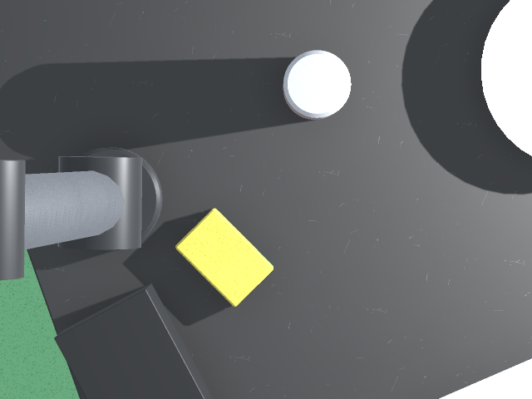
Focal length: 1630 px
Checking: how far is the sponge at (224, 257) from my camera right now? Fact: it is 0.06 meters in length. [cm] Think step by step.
True size ≈ 6.0 cm (as stated)
Edges: (194, 226), (255, 287)
Apparent size = √((255 - 194)² + (287 - 226)²) = 86 px
Distance = focal length × true size / apparent size = 1630 × 6.0 / 86 = 113.7 cm
